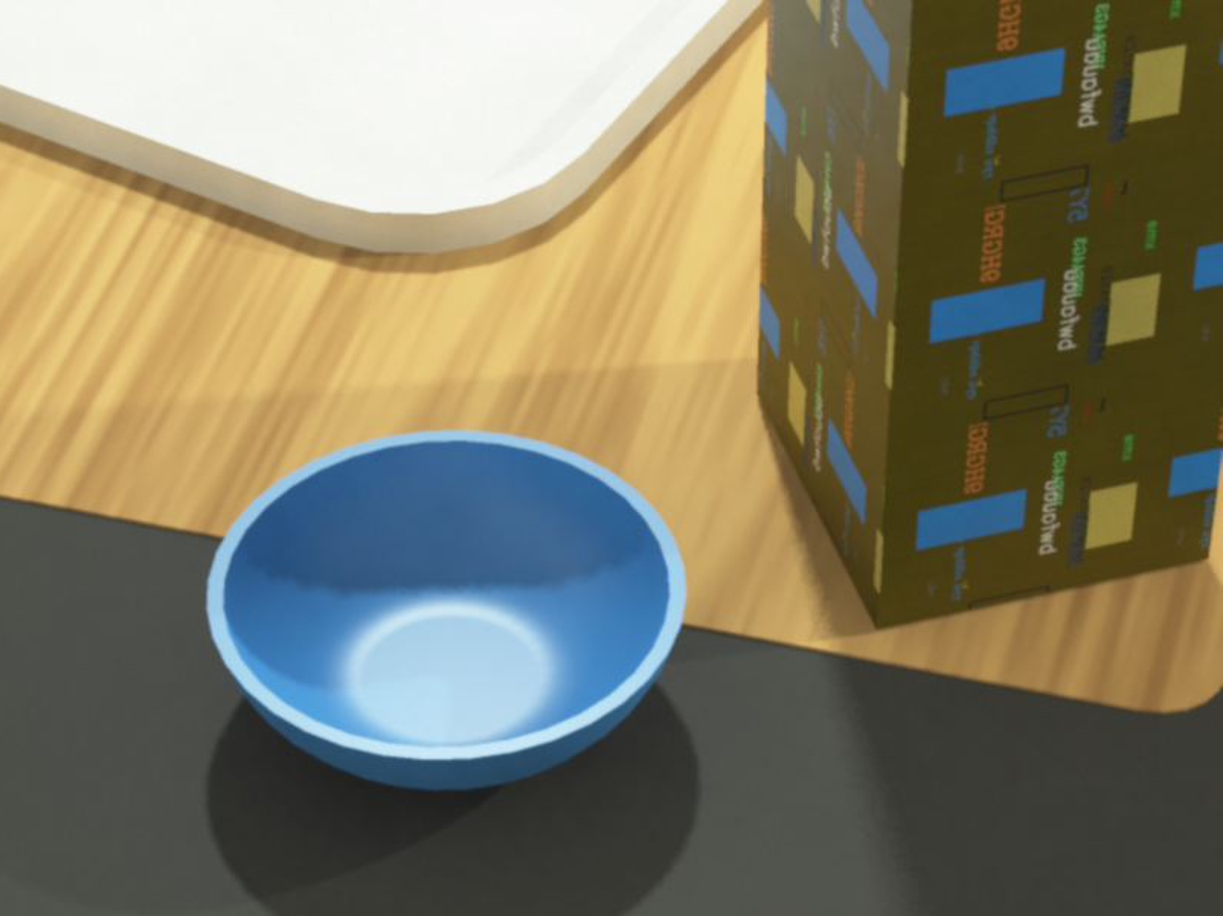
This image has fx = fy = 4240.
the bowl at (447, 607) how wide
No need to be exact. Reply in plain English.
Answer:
9 centimeters wide.
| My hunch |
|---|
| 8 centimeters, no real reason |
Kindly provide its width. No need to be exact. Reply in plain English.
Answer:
roughly 9 centimeters
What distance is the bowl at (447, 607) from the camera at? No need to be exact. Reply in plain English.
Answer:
Roughly 83 centimeters.
